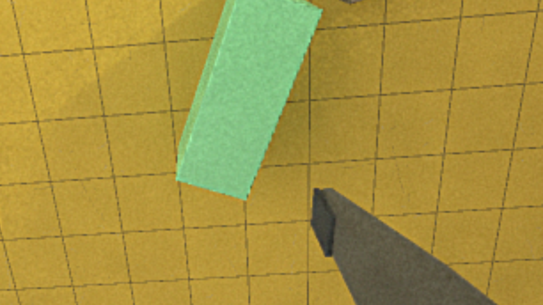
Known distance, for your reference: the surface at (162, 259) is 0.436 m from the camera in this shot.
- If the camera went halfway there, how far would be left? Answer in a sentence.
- Going by the figure you gave, it's 0.218 m.
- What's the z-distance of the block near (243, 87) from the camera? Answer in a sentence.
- The distance between the lens and the block near (243, 87) is 0.316 m.
